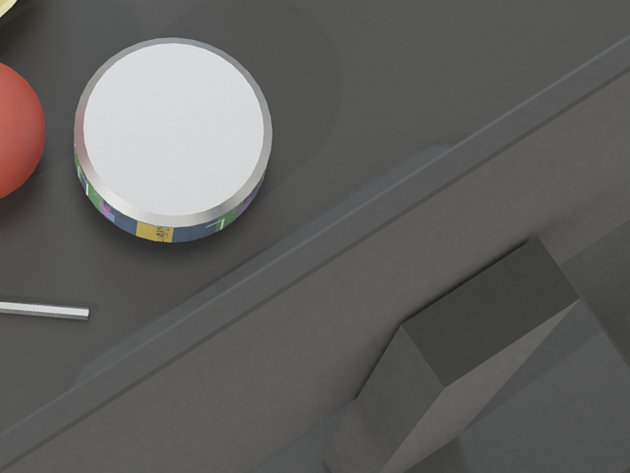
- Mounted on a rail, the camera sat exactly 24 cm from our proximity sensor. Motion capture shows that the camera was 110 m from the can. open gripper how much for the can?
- Just about 8.4 cm.
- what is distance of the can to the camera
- It looks closer to 107 cm, so I'd double-check that 110 m.
